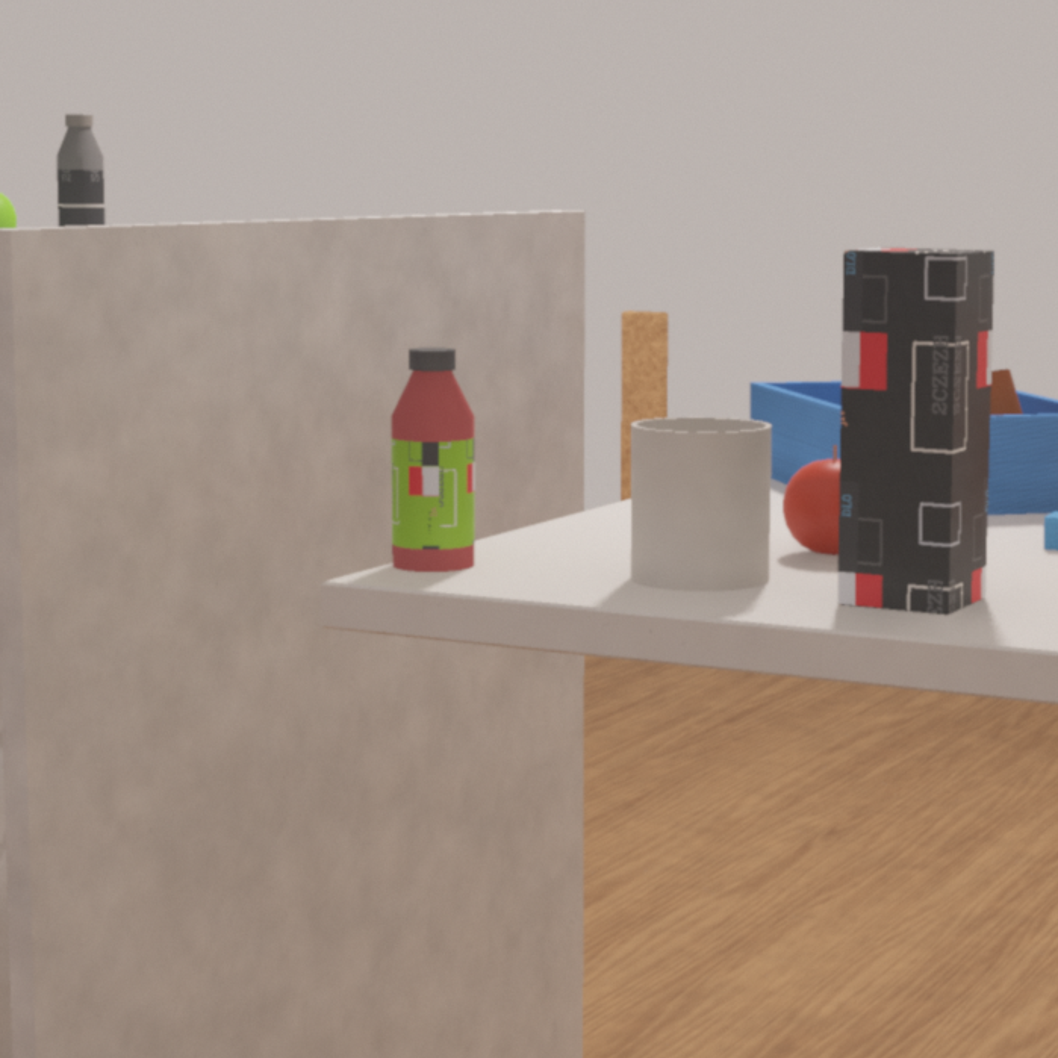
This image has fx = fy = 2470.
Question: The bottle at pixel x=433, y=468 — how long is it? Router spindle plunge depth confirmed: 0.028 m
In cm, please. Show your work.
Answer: Distance: about 157.6 cm
Endpoints: (431, 348), (434, 571)
Span in pixels = sqrt((434 - 431)^2 + (571 - 348)^2) = 223 px
True span = distance * span in pixels / focal length = 157.6 * 223 / 2470 = 14.2 cm
